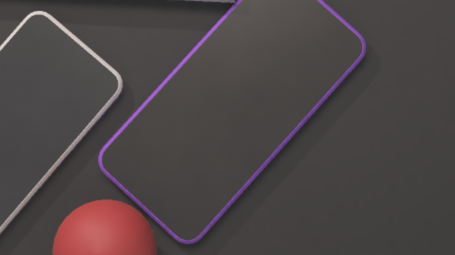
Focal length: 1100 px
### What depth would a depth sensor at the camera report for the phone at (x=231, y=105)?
The phone at (x=231, y=105) sits about 63.6 cm away.

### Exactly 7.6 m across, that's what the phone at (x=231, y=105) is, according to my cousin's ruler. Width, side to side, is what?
Roughly 7.6 cm. The 7.6 m figure must have the wrong number or unit.

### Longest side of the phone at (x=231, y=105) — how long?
It measures roughly 15.8 cm.

